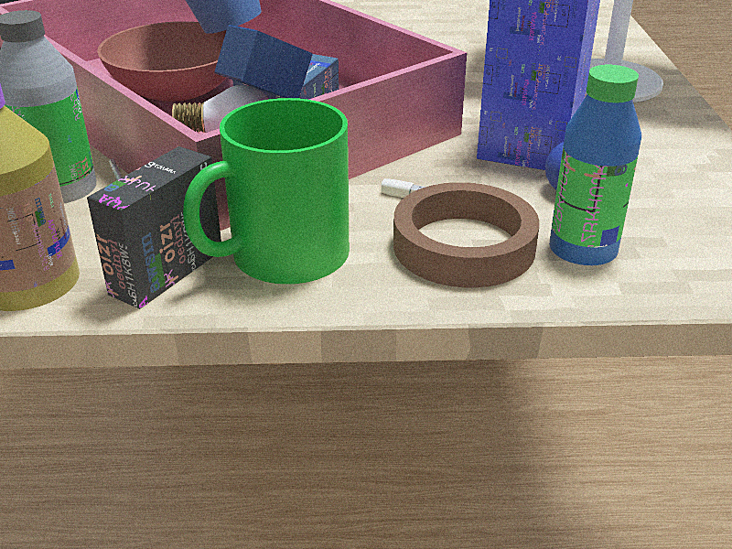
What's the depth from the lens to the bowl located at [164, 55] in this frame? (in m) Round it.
0.86 m.

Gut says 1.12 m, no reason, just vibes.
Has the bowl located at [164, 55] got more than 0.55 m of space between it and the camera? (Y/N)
Y.

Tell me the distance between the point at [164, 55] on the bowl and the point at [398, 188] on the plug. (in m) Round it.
0.34 m.

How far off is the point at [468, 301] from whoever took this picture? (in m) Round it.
0.55 m.

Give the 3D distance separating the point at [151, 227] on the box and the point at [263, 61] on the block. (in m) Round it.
0.2 m.

